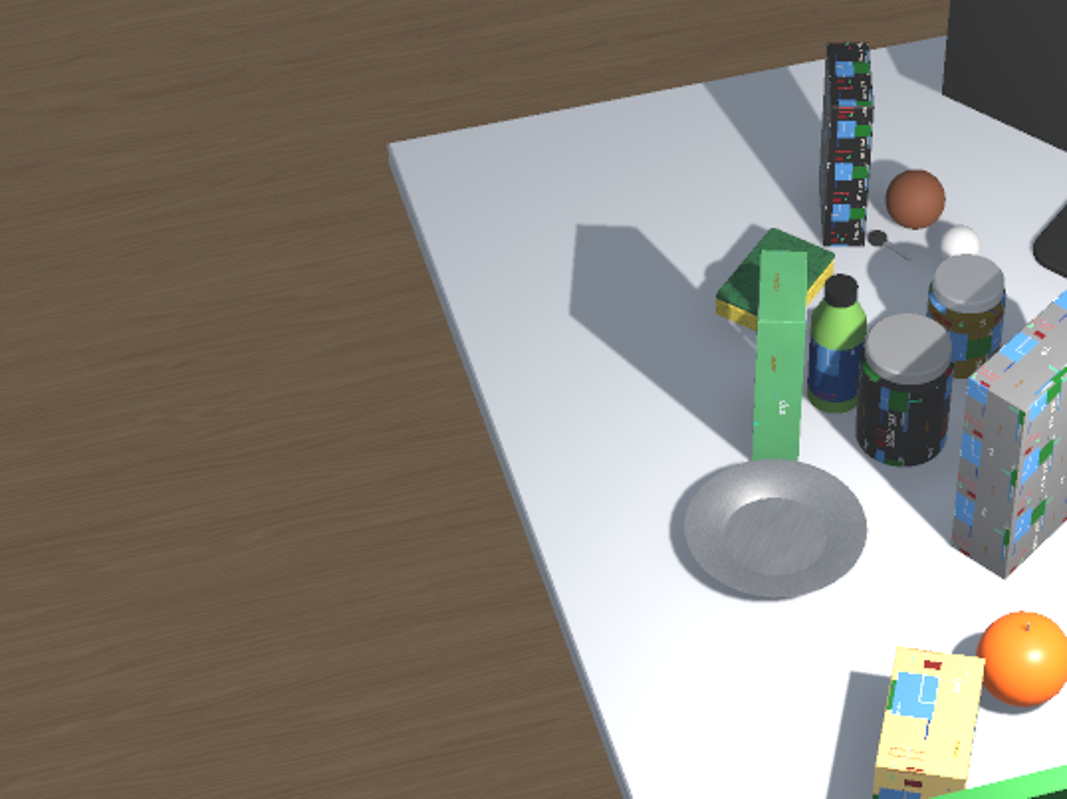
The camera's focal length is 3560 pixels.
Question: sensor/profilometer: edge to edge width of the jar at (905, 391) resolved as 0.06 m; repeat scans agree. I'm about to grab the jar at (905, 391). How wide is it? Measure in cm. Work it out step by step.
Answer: Physical size = 6.0 cm (your figure)
No estimate is needed, so the answer is 6.0 cm.
